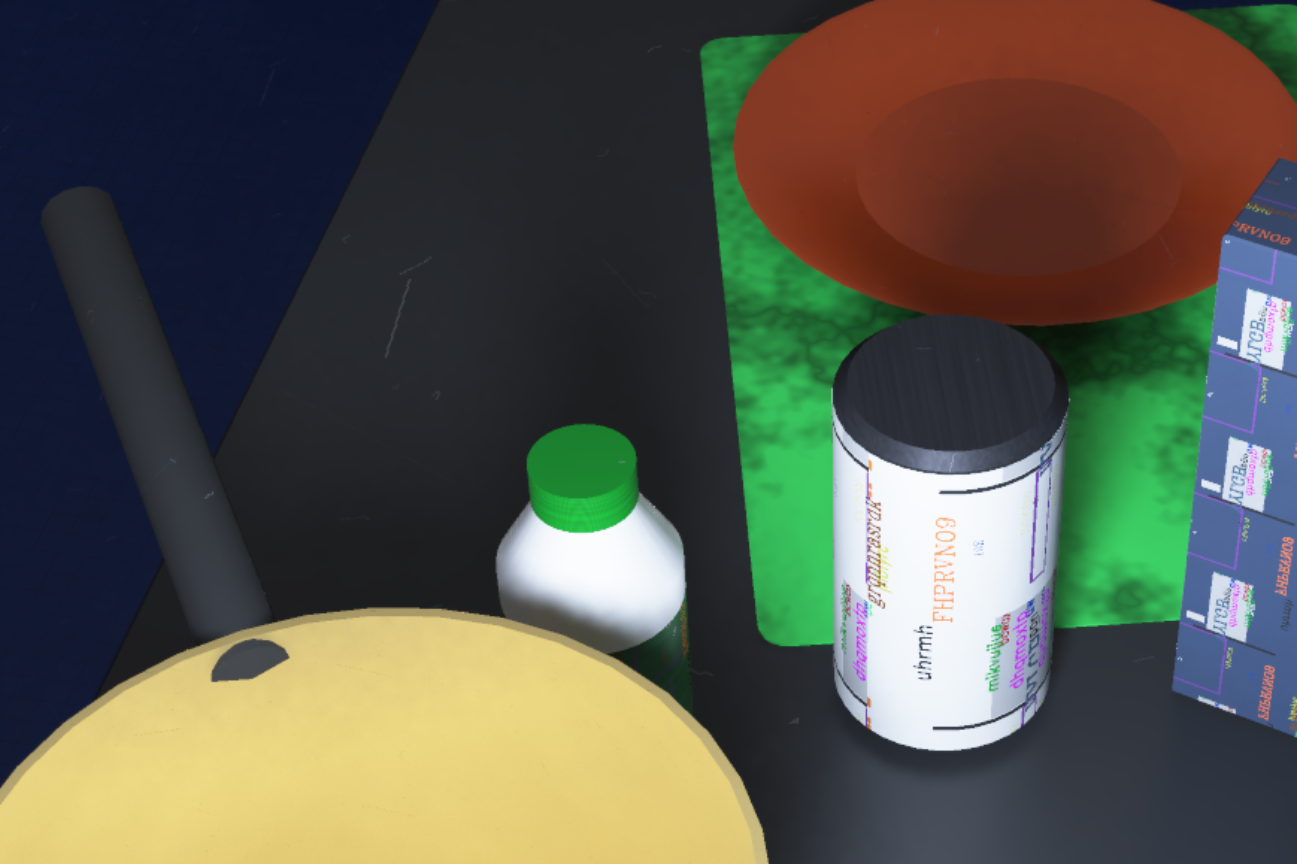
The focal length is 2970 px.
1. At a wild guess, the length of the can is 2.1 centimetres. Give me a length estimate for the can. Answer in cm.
around 13.2 centimeters
